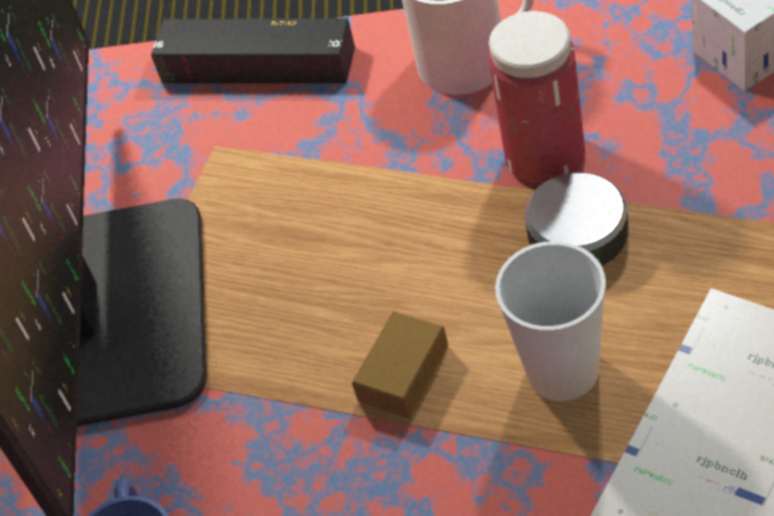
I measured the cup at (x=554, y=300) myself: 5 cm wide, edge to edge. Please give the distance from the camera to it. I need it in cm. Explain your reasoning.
True size = 5.0 cm (given)
Edge pixels: (505, 321), (602, 321)
Apparent size = 602 - 505 = 97 px
Focal length ≈ 1580 px
Depth = focal length × true size / apparent size = 1580 × 5.0 / 97 = 81.4 cm
